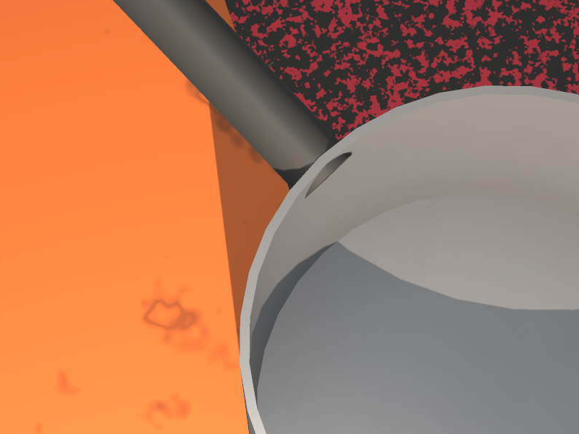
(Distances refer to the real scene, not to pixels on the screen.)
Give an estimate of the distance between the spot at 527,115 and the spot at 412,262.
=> 3 inches
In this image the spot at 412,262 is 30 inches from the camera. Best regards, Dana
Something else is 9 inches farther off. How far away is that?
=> 39 inches
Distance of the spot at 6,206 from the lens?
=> 30 inches
